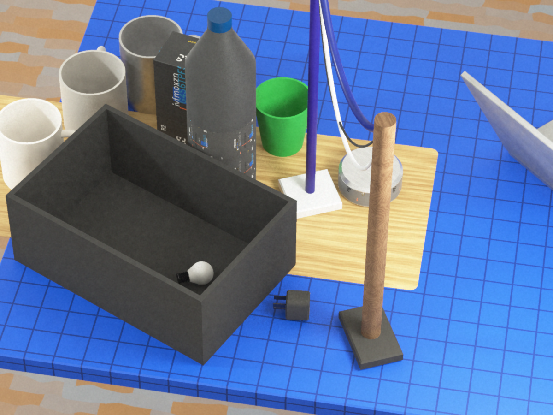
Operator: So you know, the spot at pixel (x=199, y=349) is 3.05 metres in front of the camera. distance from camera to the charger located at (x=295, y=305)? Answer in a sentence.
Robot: That's 3.11 metres.
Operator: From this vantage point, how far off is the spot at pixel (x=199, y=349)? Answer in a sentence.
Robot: No need to estimate: it's 3.05 metres.
